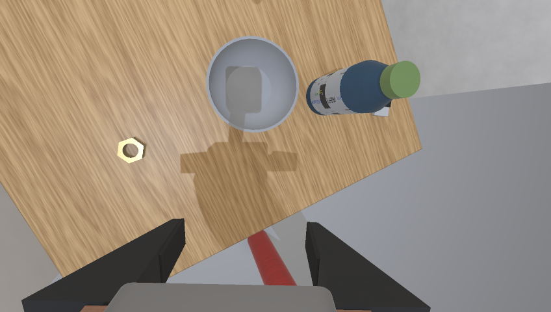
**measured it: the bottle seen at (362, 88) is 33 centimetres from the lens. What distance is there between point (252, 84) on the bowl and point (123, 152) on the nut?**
around 22.4 centimetres

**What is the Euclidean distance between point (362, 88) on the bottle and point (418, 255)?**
around 191.7 centimetres

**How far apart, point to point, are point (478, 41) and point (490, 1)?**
around 10.7 centimetres

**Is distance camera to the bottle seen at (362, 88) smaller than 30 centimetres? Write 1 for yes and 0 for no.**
0

